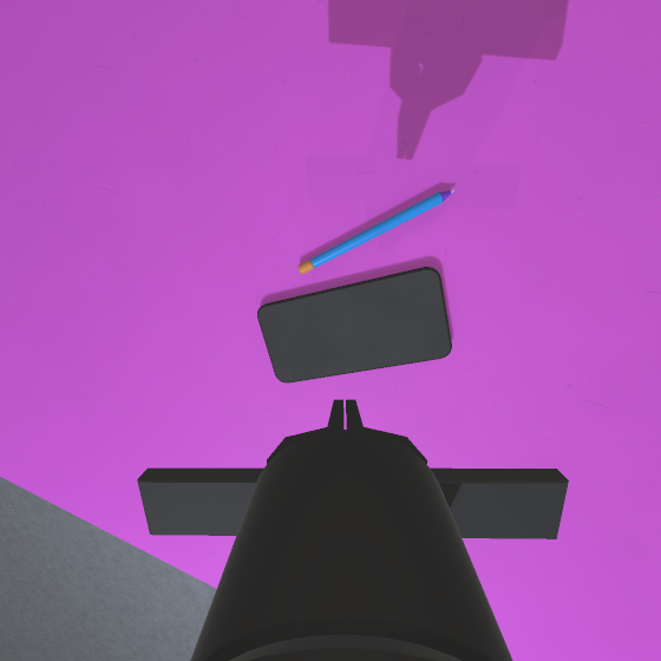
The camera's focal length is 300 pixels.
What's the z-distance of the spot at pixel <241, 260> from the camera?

The distance between the lens and the spot at pixel <241, 260> is 25.1 centimeters.

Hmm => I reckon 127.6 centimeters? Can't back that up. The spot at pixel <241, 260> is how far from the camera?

The depth of the spot at pixel <241, 260> is 25.1 centimeters.

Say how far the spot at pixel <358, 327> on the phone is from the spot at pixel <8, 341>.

The direct distance between the spot at pixel <358, 327> on the phone and the spot at pixel <8, 341> works out to 37.8 centimeters.

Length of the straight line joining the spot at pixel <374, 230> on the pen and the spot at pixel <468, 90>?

The vector from the spot at pixel <374, 230> on the pen to the spot at pixel <468, 90> has a length of 10.3 centimeters.

